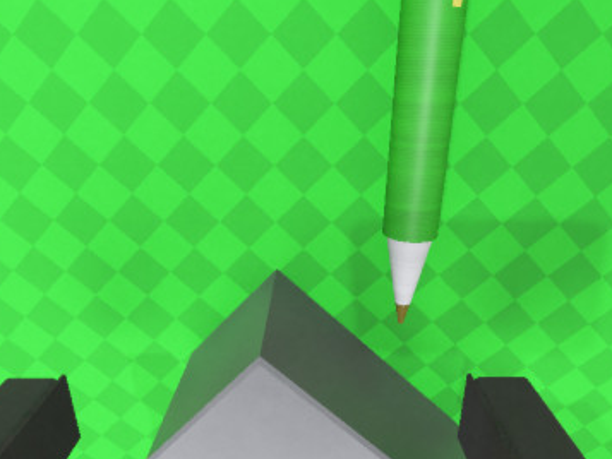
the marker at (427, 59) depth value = 110 mm
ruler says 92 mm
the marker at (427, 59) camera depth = 92 mm
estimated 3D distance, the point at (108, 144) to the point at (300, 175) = 45 mm
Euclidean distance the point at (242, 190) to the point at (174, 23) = 38 mm
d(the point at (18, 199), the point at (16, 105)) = 22 mm
